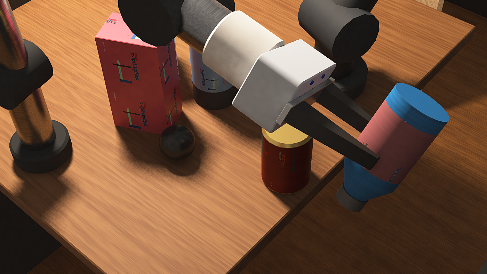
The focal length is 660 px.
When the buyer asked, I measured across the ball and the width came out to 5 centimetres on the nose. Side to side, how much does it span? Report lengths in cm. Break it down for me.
Physical span ≈ 5.0 cm (as stated)
Answer: 5.0 cm
